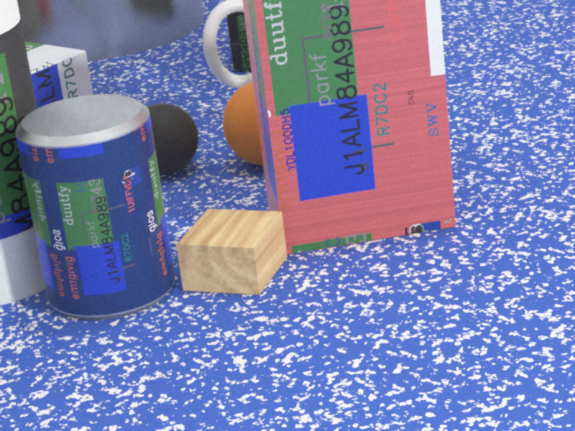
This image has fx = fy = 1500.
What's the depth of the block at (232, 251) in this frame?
0.838 metres
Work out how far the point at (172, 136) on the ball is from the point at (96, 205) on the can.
0.205 metres
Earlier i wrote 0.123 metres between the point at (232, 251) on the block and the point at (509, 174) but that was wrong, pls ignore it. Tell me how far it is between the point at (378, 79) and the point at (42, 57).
0.324 metres
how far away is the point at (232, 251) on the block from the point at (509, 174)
0.219 metres
